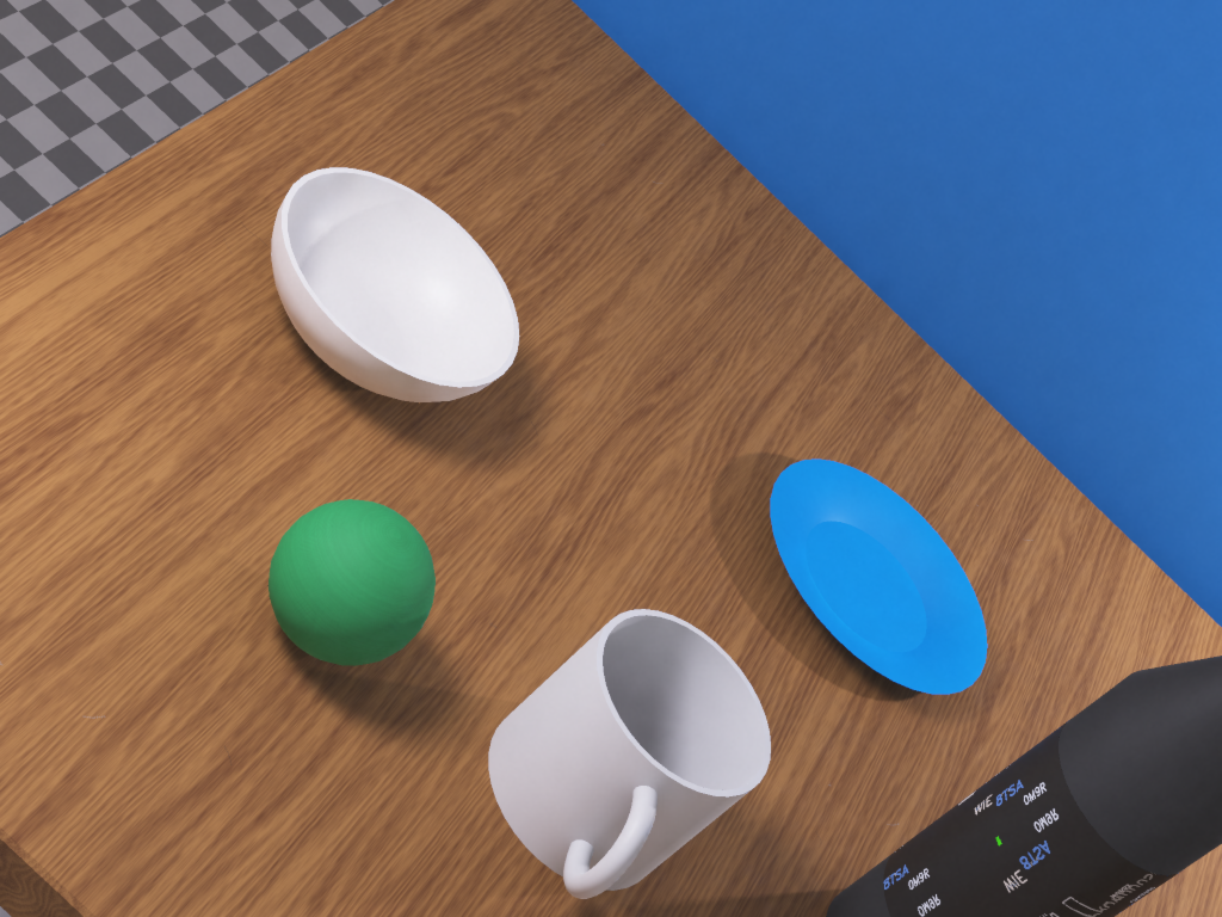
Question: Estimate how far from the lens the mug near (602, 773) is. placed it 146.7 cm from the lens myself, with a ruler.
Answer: 146.7 cm

